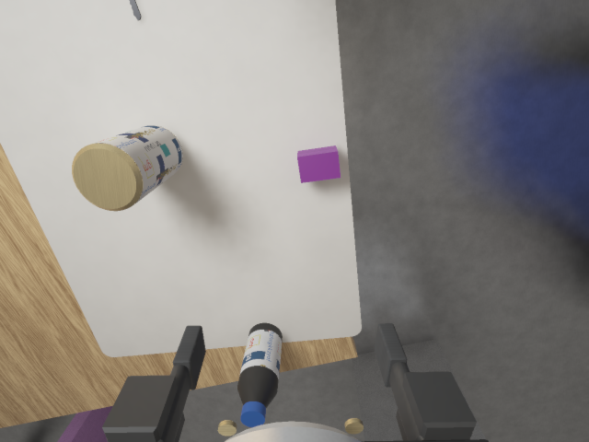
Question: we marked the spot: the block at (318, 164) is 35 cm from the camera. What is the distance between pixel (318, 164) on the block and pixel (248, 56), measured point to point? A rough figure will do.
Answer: 13 cm

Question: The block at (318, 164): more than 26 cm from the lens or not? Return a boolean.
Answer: true

